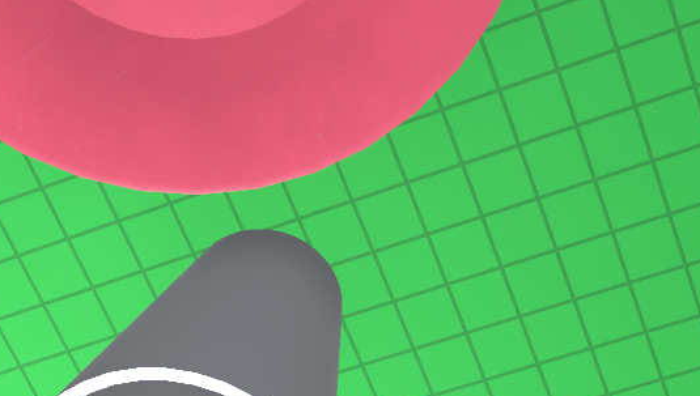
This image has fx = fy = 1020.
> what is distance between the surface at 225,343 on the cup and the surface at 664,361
0.159 metres
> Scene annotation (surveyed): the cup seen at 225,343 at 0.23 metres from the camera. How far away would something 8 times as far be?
1.84 metres
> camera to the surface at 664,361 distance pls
0.313 metres
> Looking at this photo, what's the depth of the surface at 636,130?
0.289 metres
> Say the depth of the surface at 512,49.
0.285 metres
